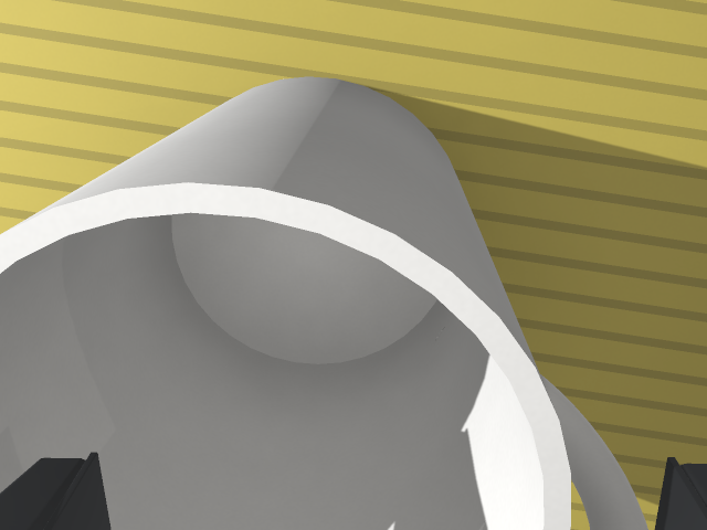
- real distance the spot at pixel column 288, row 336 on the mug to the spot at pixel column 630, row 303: 0.091 m
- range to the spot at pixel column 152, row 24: 0.169 m
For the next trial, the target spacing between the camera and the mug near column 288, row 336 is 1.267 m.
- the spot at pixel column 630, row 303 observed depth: 0.188 m
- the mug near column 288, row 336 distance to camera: 0.191 m
